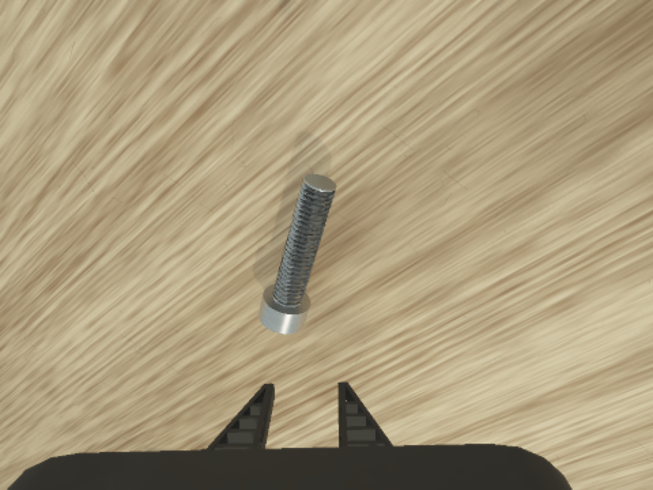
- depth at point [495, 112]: 0.22 m.
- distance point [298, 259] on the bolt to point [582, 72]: 0.14 m.
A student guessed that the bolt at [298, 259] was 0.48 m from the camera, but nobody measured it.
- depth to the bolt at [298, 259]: 0.25 m.
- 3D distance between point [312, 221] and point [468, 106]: 0.08 m.
